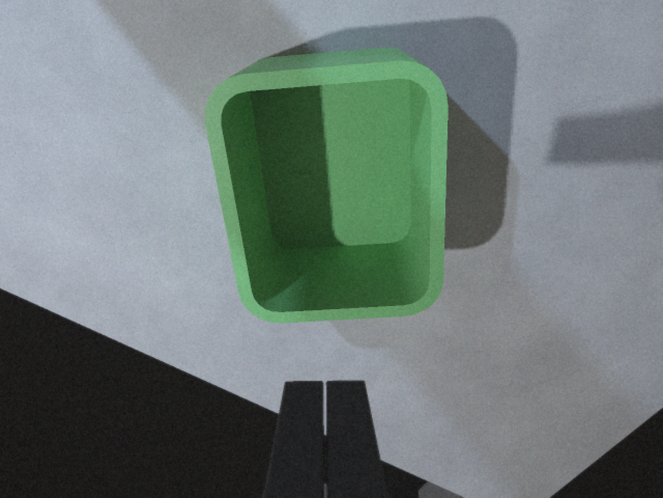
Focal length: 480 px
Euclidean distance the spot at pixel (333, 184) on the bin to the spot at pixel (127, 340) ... 197 millimeters
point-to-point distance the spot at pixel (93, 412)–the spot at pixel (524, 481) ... 1426 millimeters
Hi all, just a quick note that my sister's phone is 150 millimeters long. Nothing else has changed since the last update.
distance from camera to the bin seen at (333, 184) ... 294 millimeters
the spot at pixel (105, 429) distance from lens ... 1505 millimeters
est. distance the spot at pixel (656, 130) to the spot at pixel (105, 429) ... 1653 millimeters
